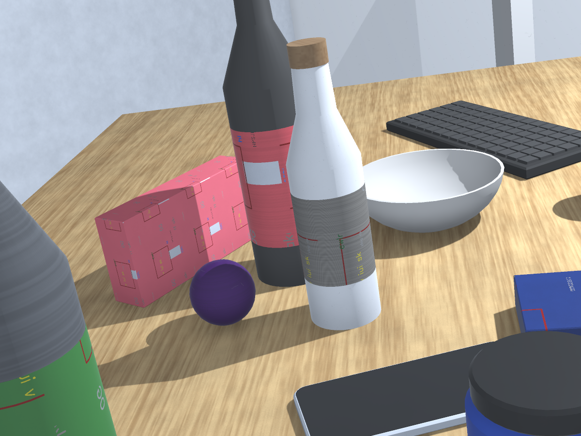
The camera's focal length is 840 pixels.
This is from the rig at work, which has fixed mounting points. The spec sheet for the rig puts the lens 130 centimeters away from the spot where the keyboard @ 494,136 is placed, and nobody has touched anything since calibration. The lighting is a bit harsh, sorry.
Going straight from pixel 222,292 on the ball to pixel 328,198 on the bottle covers 15.7 centimeters.
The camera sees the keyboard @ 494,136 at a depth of 130 centimeters.
